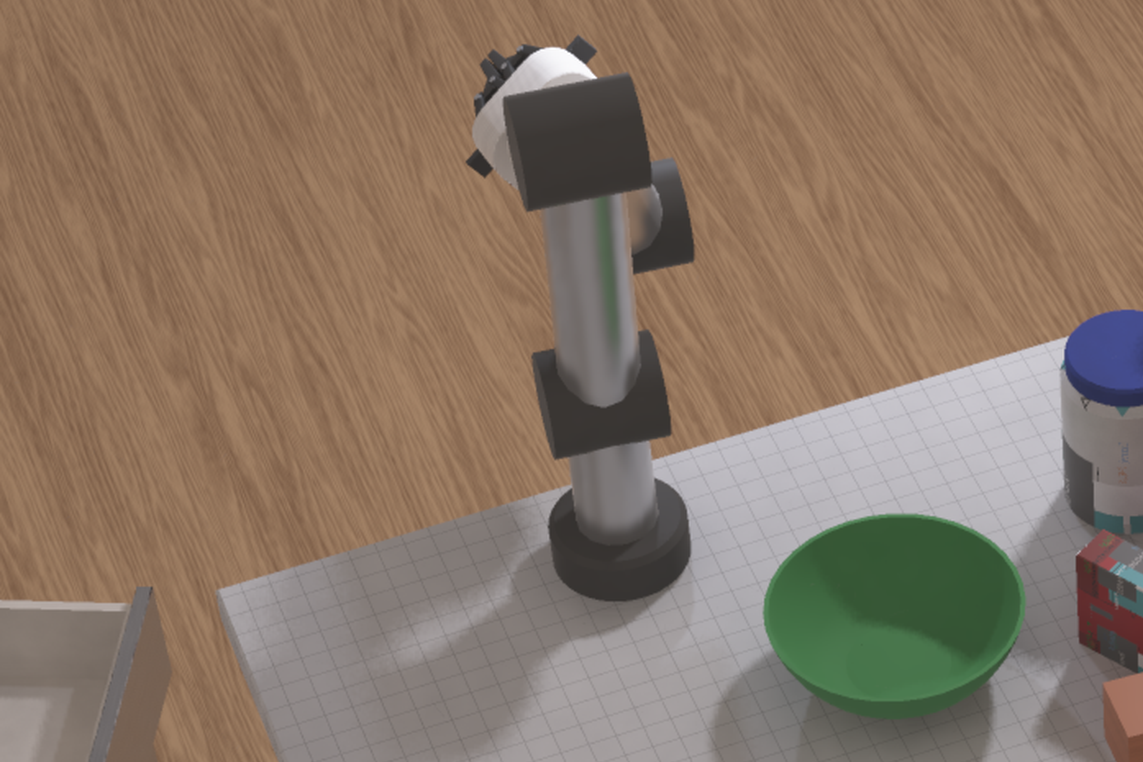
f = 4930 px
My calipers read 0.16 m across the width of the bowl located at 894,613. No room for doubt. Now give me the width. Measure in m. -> 0.16 m
